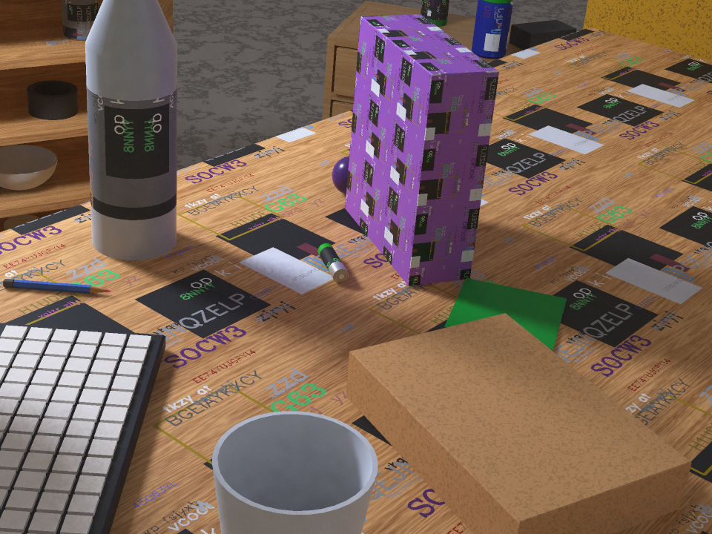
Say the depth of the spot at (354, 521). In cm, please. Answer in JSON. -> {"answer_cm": 61.4}
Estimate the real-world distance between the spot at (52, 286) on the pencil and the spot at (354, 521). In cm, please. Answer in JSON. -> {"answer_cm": 45.4}
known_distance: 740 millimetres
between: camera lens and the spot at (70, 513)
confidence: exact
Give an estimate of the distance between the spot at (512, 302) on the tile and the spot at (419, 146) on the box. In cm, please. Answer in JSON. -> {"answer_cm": 16.6}
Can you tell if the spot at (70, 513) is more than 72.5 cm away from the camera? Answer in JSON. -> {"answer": true}
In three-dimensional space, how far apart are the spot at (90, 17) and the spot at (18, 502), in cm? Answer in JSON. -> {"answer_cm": 180.6}
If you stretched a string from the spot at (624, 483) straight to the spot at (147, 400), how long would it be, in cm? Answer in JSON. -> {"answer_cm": 35}
